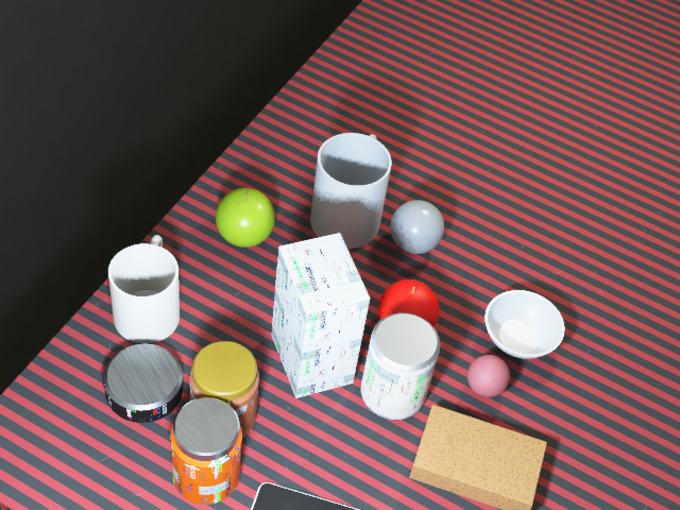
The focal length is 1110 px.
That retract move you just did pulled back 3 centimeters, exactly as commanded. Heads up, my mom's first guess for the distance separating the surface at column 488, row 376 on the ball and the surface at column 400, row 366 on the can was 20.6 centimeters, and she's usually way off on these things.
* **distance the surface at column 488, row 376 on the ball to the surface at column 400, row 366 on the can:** 13.2 centimeters
